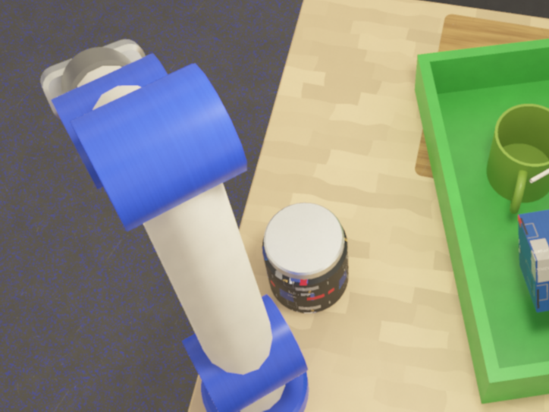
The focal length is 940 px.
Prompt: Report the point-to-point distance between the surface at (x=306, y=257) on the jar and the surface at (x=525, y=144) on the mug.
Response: 33.3 cm

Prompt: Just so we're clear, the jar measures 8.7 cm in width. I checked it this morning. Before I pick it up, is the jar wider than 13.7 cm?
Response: no

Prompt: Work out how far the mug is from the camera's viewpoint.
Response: 113.9 cm

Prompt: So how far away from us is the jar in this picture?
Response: 95.5 cm

